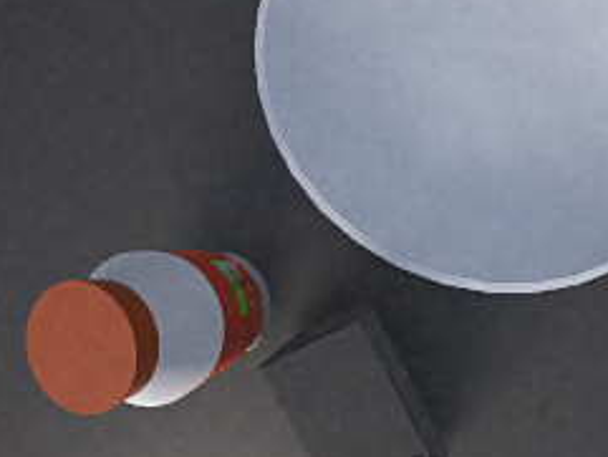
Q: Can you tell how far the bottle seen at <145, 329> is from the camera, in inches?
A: 4.9 in.
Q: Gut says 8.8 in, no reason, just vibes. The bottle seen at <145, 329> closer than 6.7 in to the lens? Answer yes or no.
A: Yes.
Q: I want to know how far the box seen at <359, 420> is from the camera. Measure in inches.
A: 6 in.
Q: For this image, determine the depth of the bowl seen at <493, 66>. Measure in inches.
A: 8.3 in.
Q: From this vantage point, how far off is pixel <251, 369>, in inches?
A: 8.9 in.
